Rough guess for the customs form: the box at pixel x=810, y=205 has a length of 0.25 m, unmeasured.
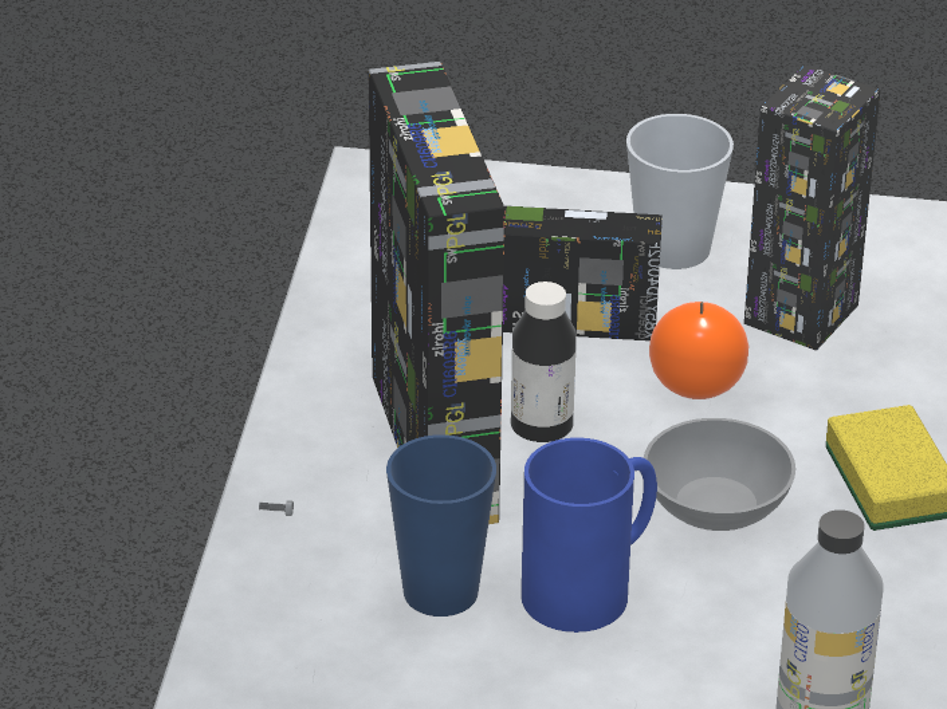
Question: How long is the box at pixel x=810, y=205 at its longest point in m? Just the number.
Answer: 0.22

